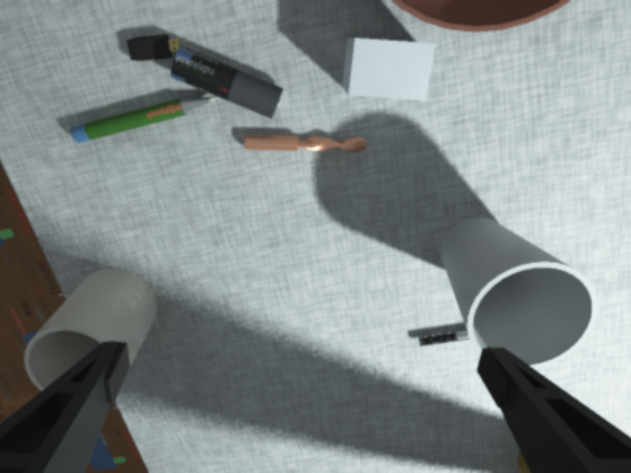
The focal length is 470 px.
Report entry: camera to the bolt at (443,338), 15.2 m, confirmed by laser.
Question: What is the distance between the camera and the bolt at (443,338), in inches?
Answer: About 15.2 inches, going by the photo. Is 15.2 m a typo?

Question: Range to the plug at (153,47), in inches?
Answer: 11.7 inches

